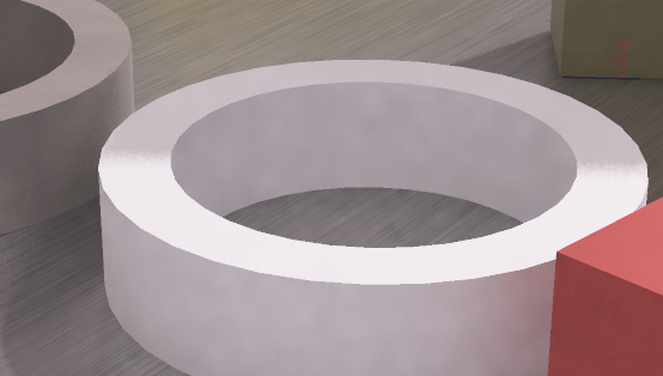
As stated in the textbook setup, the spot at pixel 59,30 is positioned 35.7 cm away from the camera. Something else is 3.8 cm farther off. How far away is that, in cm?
39.5 cm
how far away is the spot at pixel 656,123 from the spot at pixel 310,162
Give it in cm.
about 8 cm
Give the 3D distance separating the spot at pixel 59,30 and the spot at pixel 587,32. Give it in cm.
about 11.4 cm
